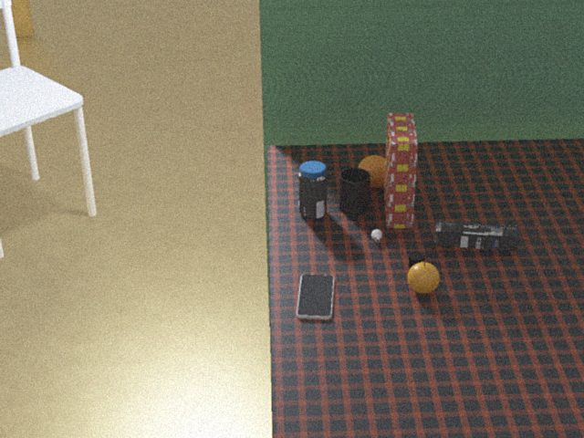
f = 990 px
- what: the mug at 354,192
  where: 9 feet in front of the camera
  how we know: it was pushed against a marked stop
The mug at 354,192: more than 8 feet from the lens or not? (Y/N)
Y.

